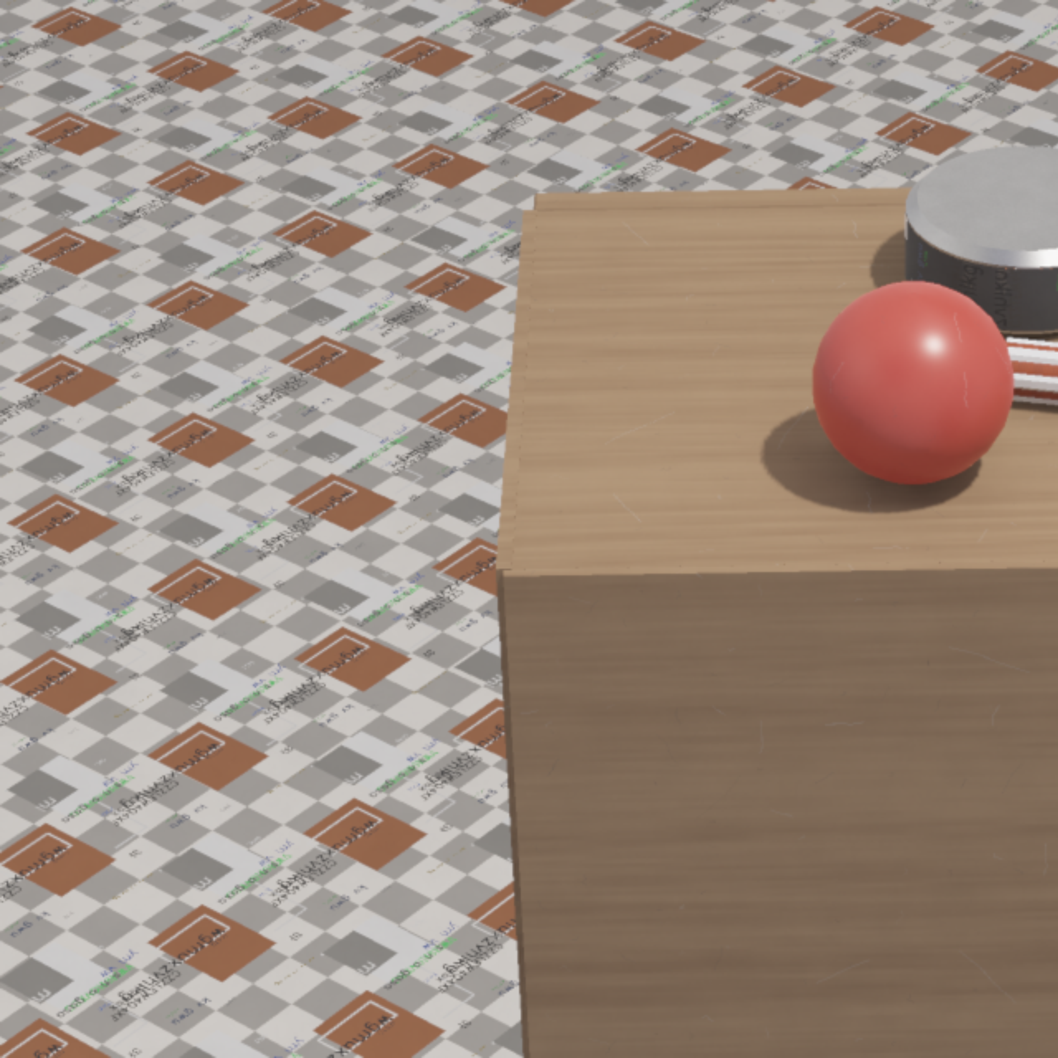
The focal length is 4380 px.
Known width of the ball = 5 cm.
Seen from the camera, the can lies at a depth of 117 cm.
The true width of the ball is 5 cm.
